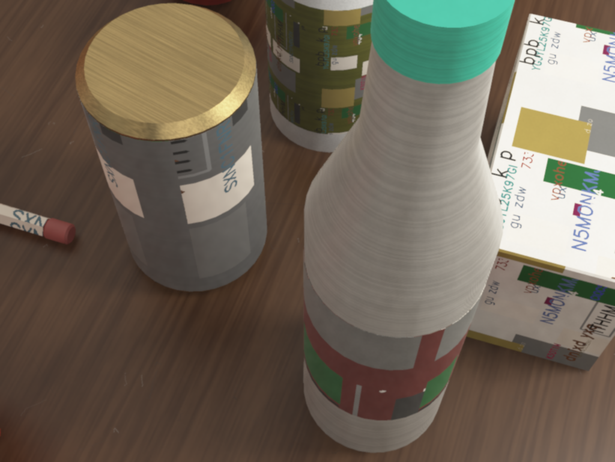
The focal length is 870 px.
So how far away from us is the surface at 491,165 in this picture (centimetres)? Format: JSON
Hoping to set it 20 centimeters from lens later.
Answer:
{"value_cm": 34.7}
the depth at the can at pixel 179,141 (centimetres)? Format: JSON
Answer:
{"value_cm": 30.4}
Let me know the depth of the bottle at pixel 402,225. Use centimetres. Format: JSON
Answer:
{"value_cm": 23}
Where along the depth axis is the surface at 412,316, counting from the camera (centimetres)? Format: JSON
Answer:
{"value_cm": 25.4}
